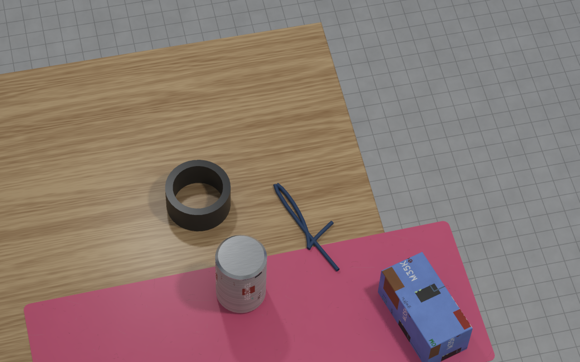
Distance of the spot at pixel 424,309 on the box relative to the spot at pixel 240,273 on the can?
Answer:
0.9ft.
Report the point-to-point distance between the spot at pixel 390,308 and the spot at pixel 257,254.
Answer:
0.7ft.
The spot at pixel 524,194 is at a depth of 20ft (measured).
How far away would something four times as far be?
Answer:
80ft.
